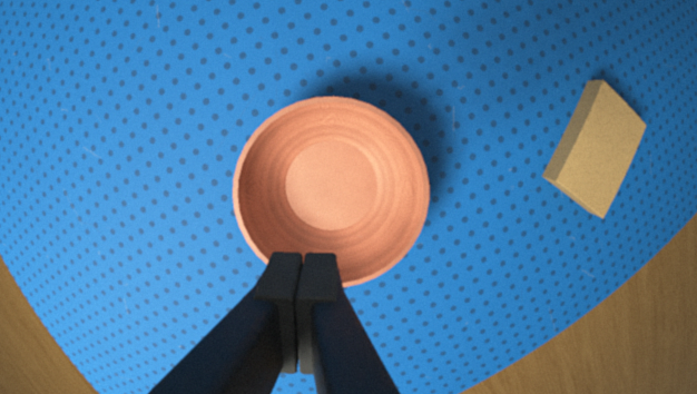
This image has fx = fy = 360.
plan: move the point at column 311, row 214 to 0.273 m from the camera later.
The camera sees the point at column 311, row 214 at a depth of 0.236 m.
